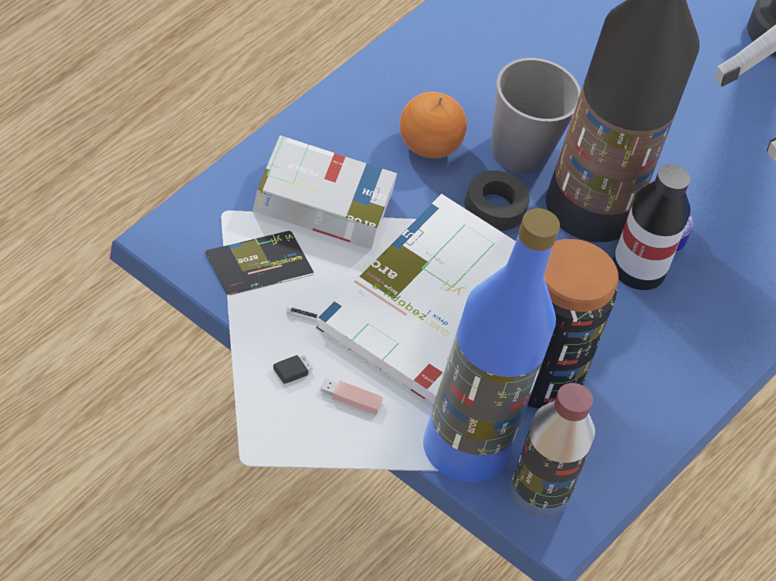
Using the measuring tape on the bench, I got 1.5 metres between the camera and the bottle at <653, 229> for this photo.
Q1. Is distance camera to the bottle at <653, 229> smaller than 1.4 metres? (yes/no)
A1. No.

